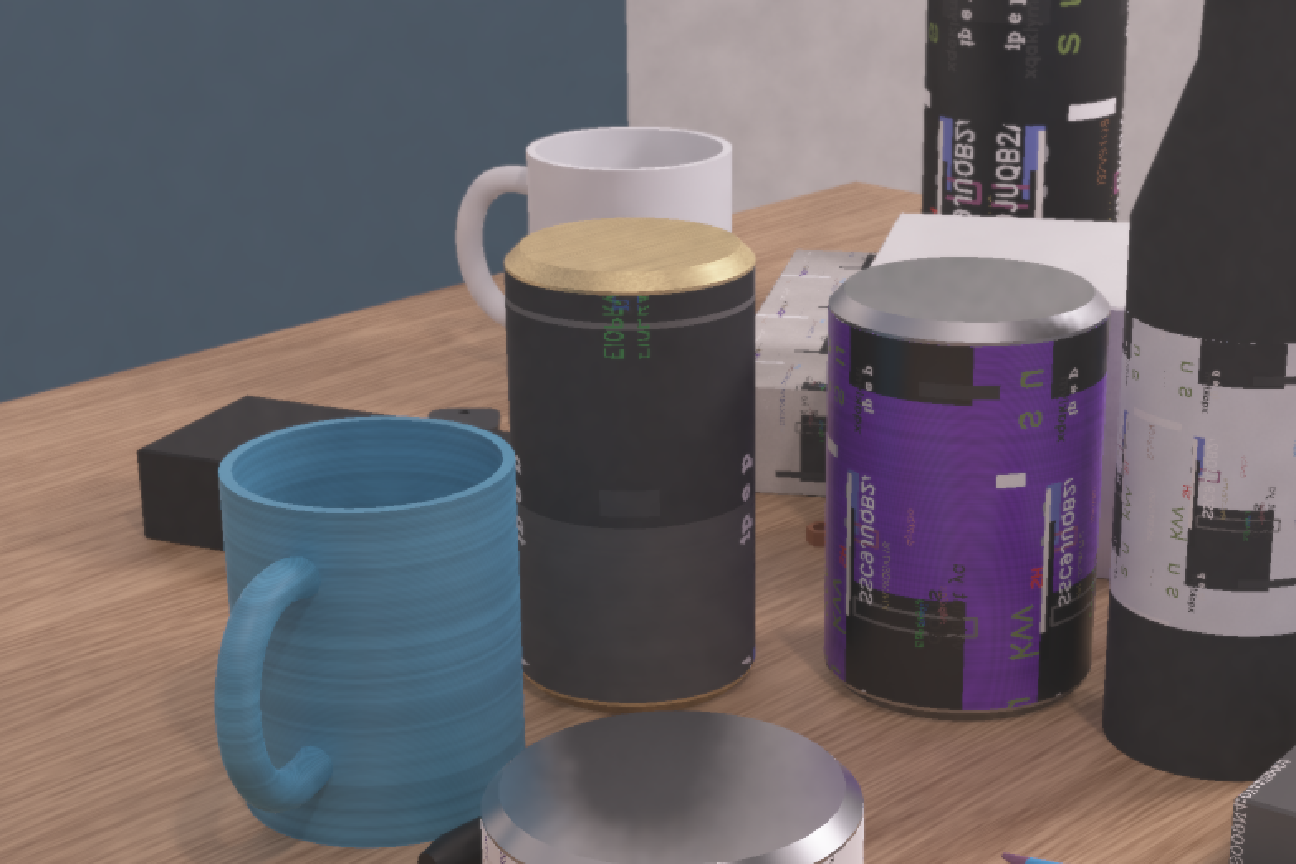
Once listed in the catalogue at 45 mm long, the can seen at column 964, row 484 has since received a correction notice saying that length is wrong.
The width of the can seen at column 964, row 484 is 72 mm.
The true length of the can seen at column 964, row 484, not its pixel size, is 126 mm.
